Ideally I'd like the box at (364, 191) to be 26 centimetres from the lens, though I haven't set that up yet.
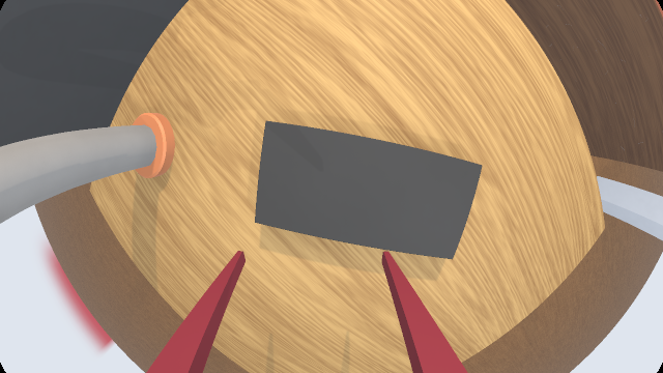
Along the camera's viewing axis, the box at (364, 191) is 21 centimetres out.
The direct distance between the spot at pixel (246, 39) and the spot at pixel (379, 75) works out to 16 centimetres.
